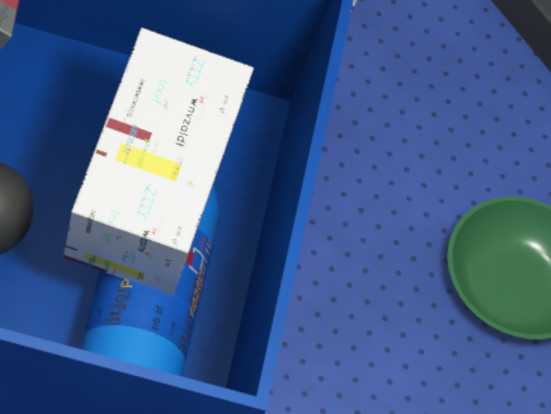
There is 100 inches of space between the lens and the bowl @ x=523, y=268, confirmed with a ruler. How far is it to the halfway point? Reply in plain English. It works out to 50 inches.
